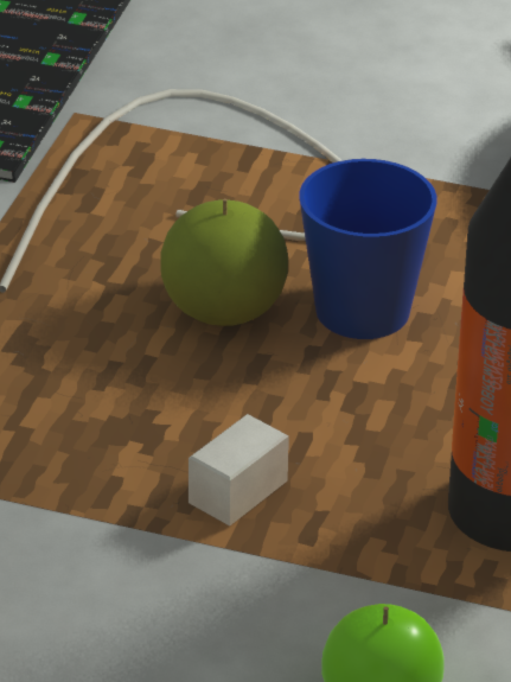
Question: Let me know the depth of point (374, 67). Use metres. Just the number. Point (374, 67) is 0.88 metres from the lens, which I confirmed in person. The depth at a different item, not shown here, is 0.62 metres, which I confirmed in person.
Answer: 0.88

